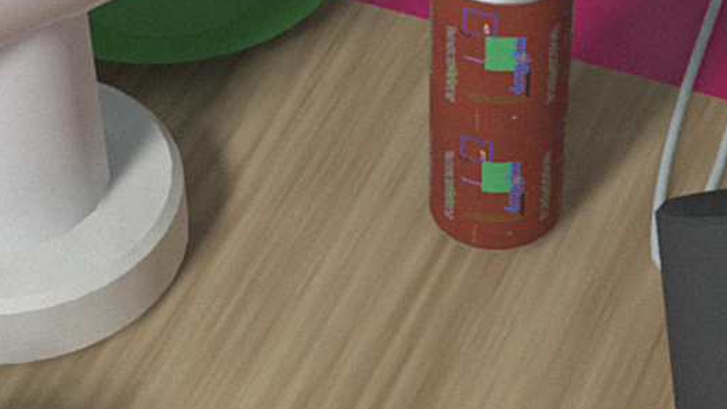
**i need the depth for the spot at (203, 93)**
~96.1 centimetres

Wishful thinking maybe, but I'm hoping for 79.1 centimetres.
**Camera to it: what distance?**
~96.1 centimetres

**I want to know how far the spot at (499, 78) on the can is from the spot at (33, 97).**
~16.6 centimetres

